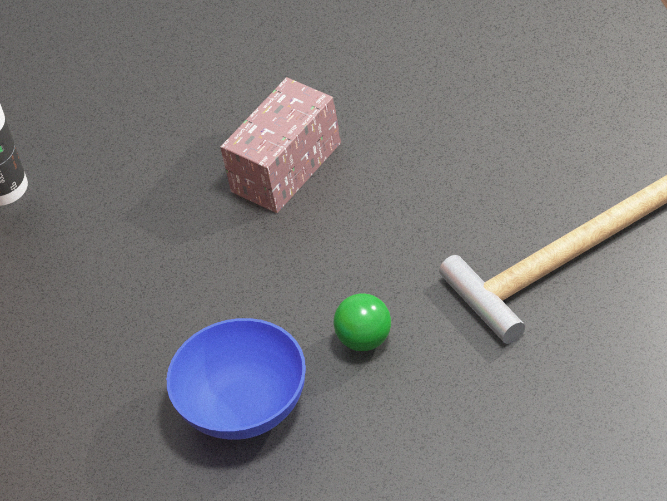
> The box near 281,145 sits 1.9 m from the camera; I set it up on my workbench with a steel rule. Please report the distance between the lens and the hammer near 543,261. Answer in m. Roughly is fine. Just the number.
1.8
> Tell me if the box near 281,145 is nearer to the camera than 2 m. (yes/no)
Yes.
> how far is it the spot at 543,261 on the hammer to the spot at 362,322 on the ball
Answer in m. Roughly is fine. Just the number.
0.2
